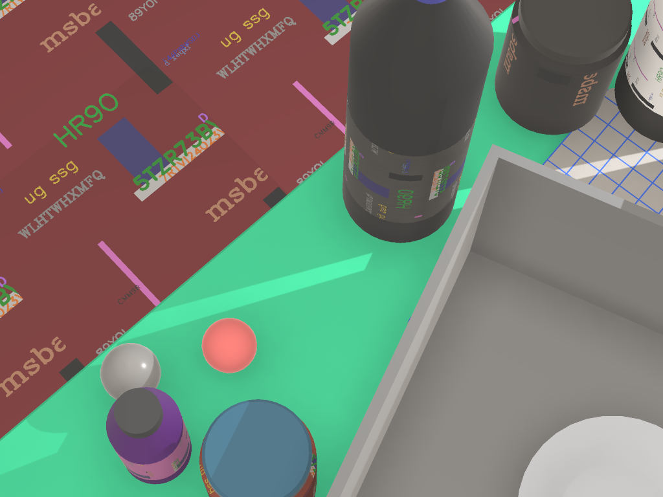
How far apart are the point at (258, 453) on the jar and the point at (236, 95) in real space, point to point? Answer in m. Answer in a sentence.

A string stretched from the point at (258, 453) on the jar to the point at (236, 95) would measure 1.189 m.

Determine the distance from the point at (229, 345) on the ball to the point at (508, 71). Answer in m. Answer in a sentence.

The straight-line distance between the point at (229, 345) on the ball and the point at (508, 71) is 0.294 m.

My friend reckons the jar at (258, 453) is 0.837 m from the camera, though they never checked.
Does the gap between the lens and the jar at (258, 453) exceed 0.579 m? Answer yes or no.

yes

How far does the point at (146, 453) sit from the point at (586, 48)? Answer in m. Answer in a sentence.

A straight line from the point at (586, 48) to the point at (146, 453) would be 0.411 m long.

